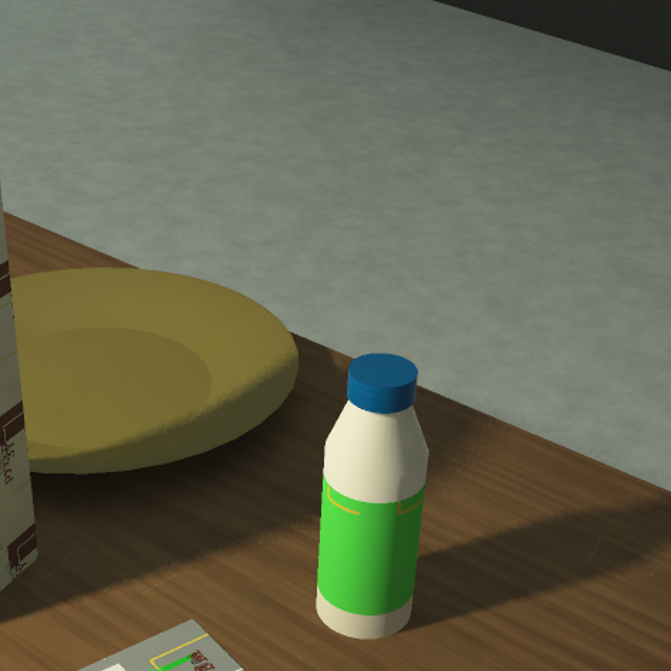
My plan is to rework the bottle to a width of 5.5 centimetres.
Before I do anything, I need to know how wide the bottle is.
4.5 centimetres or so.

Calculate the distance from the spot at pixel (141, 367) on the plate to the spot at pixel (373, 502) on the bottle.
Straight line: 29 centimetres.

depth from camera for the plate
Somewhere near 80.7 centimetres.

